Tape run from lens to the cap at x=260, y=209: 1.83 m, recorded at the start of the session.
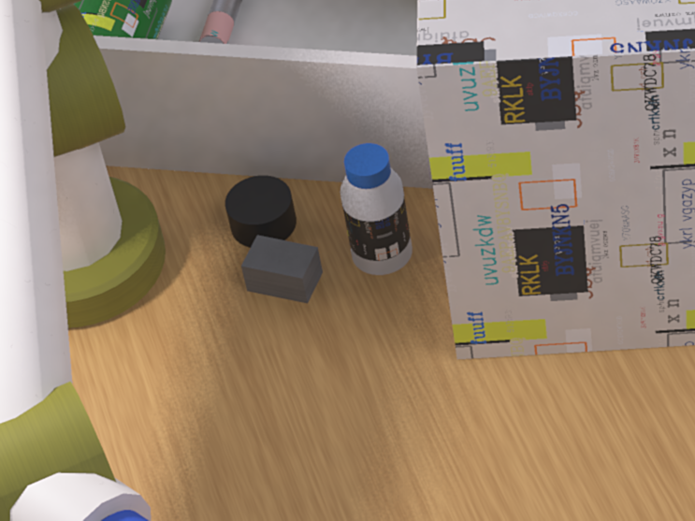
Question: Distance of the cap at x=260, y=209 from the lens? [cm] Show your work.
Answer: Distance from the camera = 183.0 cm (given)
No estimate is needed, so the answer is 183.0 cm.
